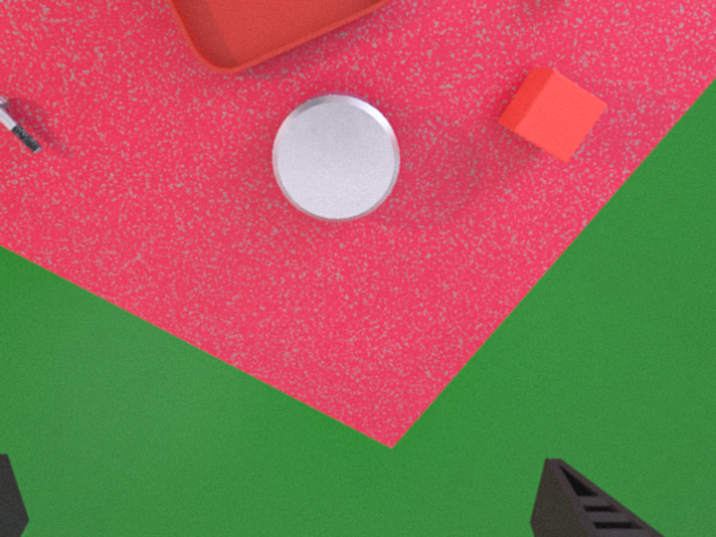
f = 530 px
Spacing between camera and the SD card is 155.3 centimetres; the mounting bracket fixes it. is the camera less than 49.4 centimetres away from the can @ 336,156 Yes.
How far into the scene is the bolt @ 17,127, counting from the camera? About 36.3 centimetres from the camera.
